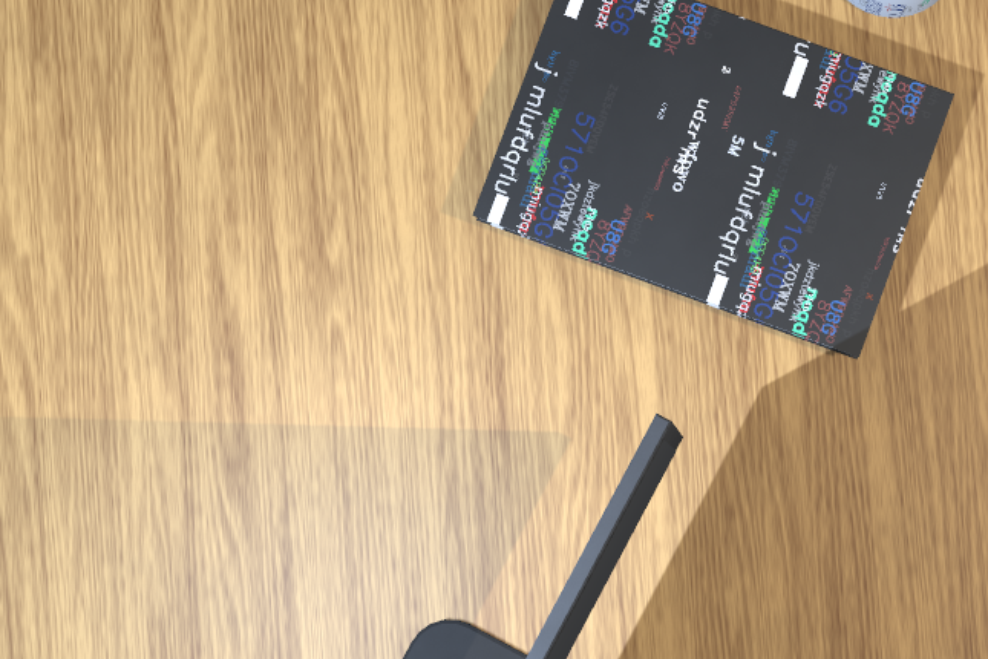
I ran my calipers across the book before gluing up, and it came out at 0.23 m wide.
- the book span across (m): 0.23
